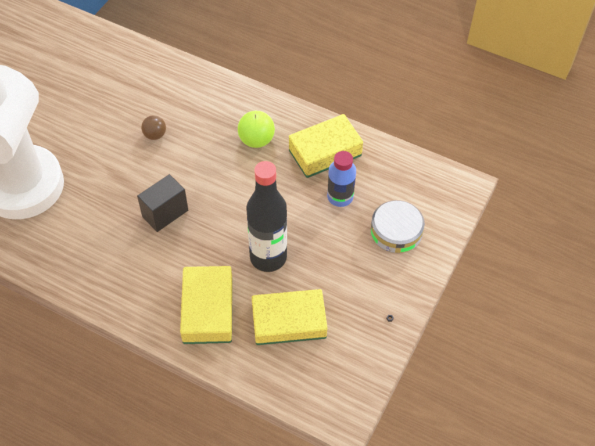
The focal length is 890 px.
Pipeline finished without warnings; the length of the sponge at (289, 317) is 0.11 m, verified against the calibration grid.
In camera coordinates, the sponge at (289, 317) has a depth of 1.36 m.
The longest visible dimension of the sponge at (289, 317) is 0.11 m.
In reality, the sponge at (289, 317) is 0.08 m wide.
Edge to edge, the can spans 0.08 m.
